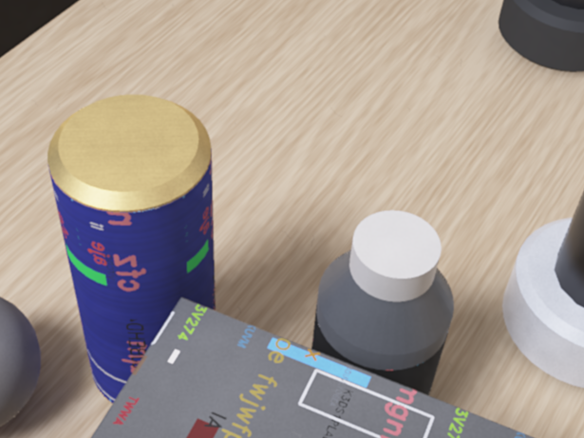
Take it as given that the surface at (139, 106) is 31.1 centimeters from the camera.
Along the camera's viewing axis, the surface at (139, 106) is 31.1 centimeters out.
